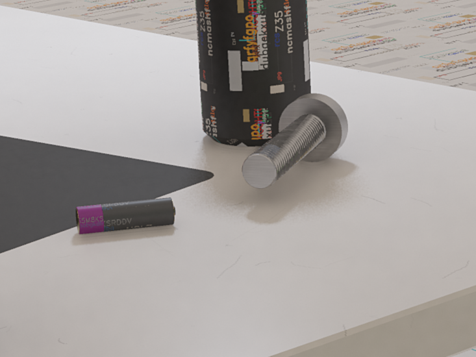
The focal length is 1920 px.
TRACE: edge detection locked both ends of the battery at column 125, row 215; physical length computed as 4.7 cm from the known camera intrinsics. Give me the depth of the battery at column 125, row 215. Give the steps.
Actual size ≈ 4.7 cm (as stated)
Endpoints: (76, 220), (174, 210)
Size in the image = sqrt((174 - 76)^2 + (220 - 210)^2) = 99 px
Distance = focal length * actual size / size in the image = 1920 * 4.7 / 99 = 91.2 cm
